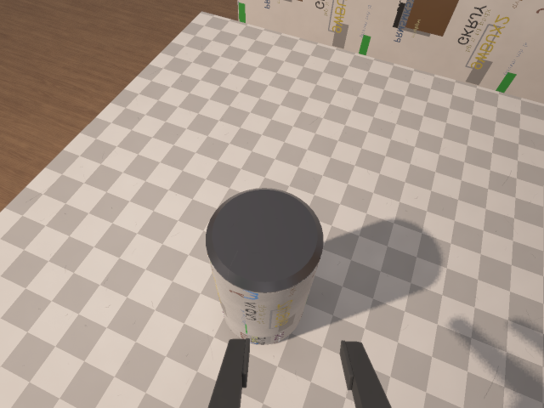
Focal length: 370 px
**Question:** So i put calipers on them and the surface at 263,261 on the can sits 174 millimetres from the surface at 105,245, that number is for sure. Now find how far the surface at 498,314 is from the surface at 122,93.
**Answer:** about 394 millimetres

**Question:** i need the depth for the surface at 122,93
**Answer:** about 385 millimetres

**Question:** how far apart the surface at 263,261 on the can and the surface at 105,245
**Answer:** 174 millimetres

